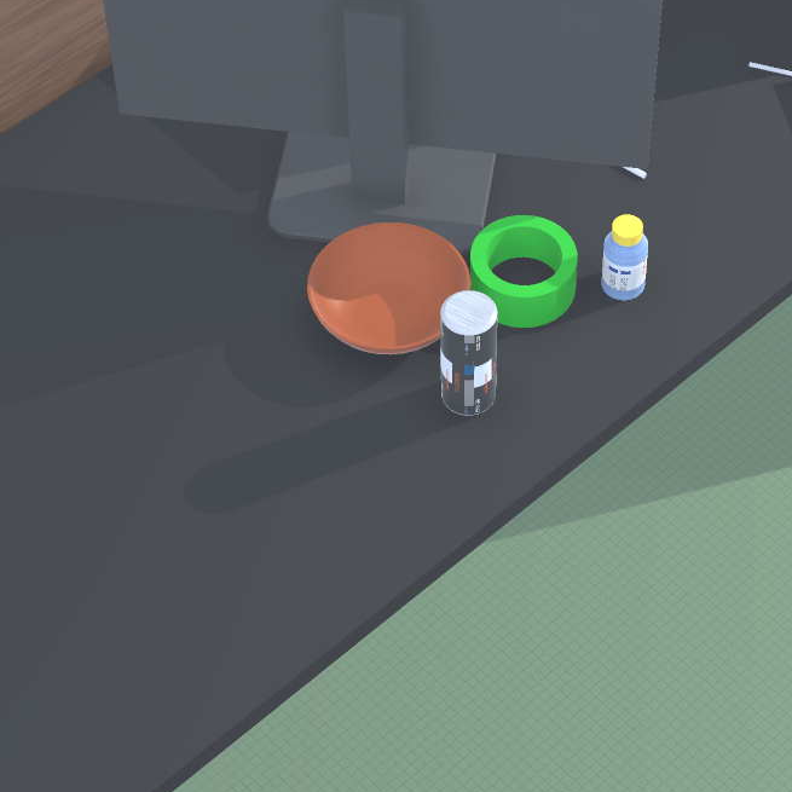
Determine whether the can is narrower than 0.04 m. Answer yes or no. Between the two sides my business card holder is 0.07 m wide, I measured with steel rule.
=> no
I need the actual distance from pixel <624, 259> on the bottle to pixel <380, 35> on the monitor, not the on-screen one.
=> approximately 0.33 m
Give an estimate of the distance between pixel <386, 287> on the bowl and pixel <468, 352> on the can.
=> approximately 0.2 m
